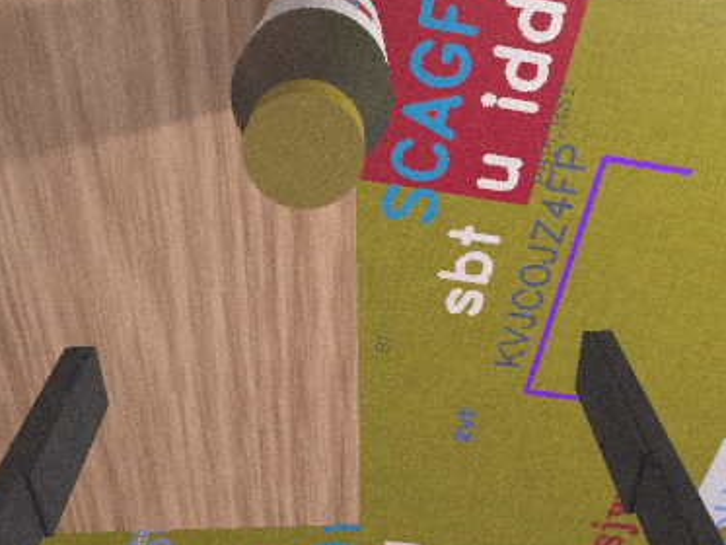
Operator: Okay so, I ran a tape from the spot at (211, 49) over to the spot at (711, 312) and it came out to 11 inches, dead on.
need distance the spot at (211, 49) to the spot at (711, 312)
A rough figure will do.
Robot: As the crow flies, the spot at (211, 49) to the spot at (711, 312) is 11 inches.
